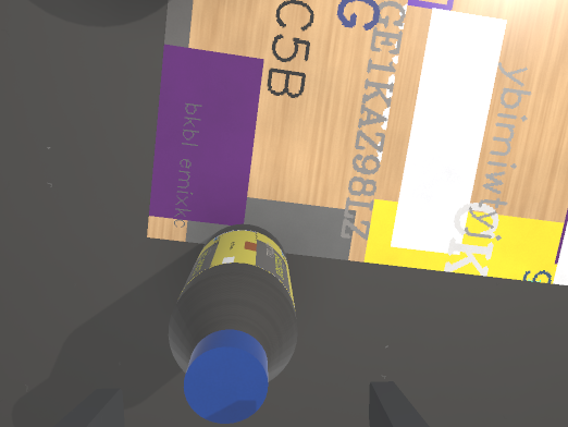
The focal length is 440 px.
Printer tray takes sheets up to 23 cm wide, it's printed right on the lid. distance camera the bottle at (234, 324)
The camera is separated from the bottle at (234, 324) by 17.5 cm.

